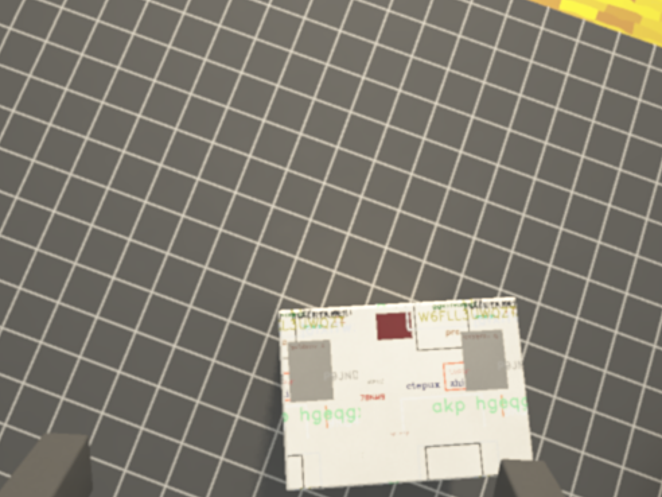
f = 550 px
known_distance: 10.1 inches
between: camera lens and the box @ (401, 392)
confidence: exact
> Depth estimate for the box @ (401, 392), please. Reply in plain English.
The box @ (401, 392) sits 10.1 inches from the camera.
